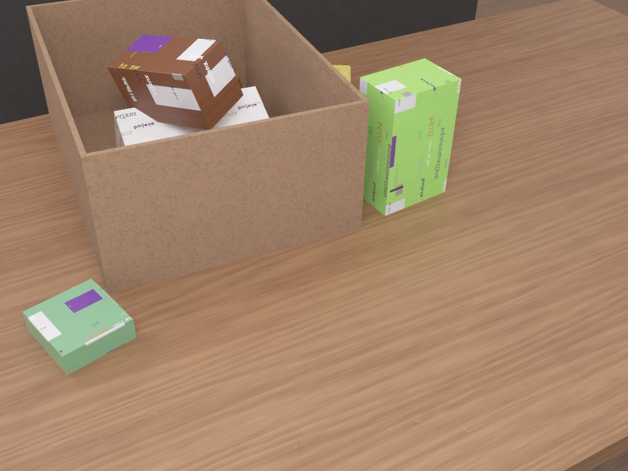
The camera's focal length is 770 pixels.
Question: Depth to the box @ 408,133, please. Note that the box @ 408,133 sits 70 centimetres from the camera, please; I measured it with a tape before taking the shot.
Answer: 70 centimetres

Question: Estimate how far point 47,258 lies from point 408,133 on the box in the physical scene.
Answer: 34.1 centimetres

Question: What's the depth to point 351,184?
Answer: 68.9 centimetres

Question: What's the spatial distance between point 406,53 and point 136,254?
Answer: 55.1 centimetres

